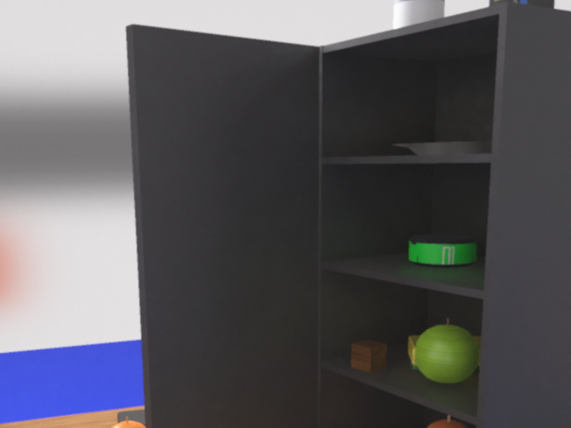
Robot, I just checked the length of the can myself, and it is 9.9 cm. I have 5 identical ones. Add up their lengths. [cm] 49.5 cm
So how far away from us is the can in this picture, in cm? ~106.5 cm
